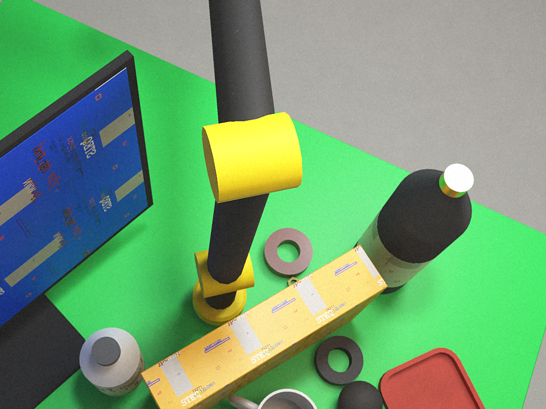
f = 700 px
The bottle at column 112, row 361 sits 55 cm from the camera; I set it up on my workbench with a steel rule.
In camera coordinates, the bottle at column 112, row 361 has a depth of 55 cm.
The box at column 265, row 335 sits 54 cm from the camera.
